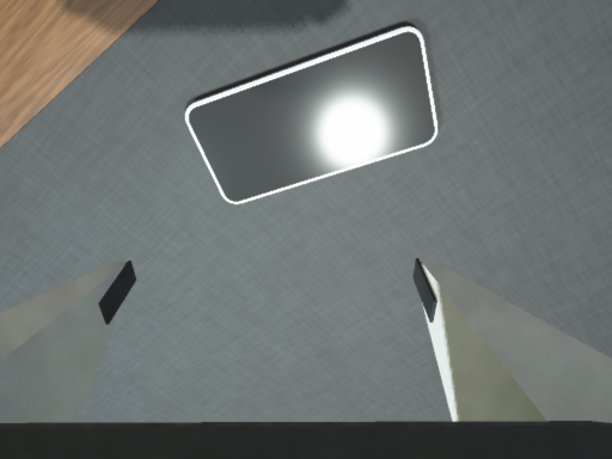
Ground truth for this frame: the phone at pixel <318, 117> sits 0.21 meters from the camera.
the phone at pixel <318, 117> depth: 0.21 meters.
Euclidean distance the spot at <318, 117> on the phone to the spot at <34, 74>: 0.15 meters.
